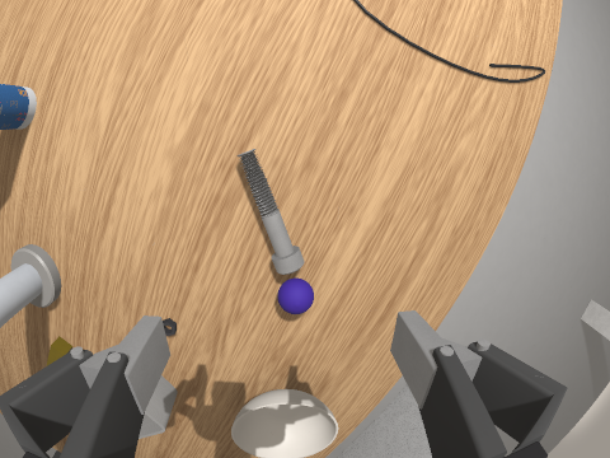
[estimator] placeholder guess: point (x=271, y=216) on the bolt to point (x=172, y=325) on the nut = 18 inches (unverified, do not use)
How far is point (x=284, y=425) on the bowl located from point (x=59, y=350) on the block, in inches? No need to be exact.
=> Roughly 14 inches.
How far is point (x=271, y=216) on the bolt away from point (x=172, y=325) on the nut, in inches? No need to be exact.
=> Roughly 7 inches.
